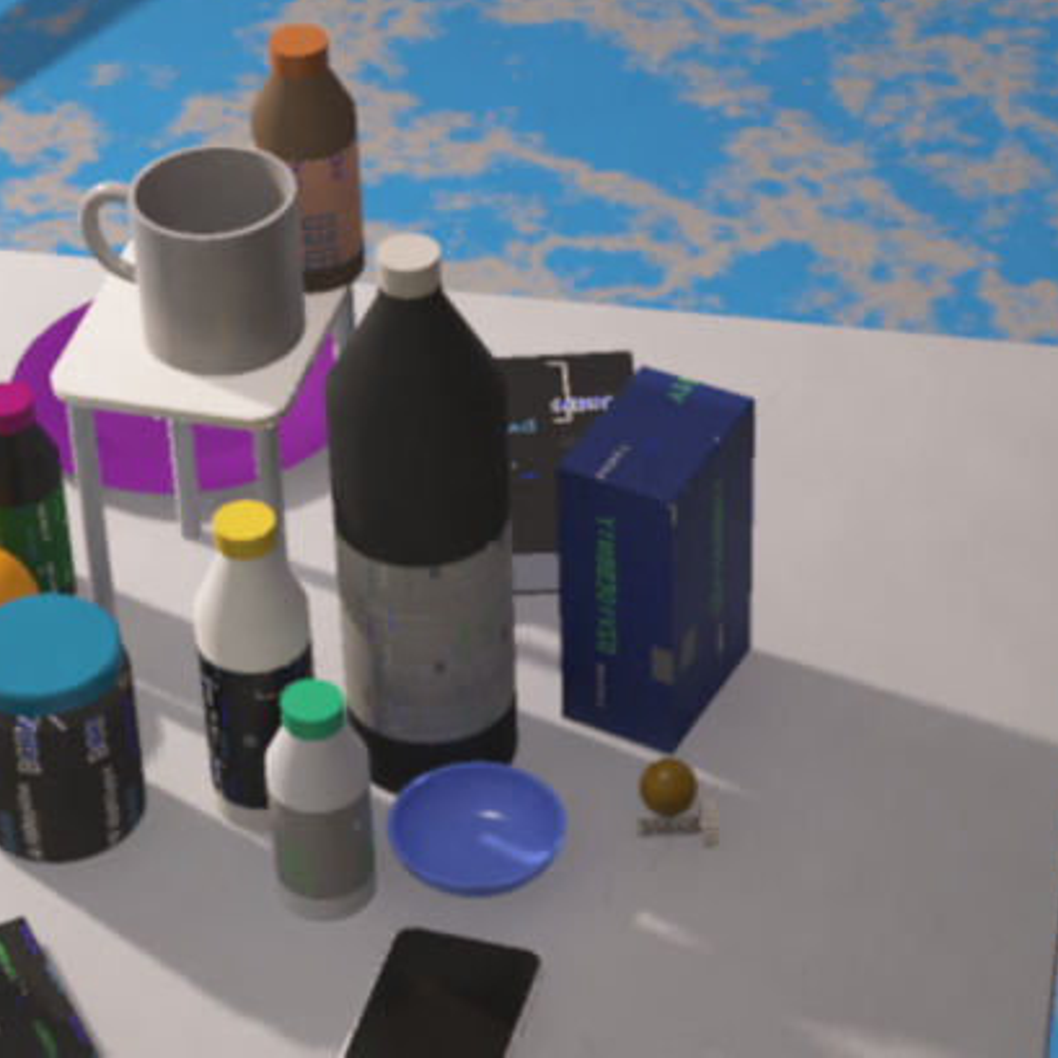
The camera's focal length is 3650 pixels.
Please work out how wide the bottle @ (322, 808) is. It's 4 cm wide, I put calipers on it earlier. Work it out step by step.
Physical size = 4.0 cm (as stated)
No estimate is needed, so the answer is 4.0 cm.
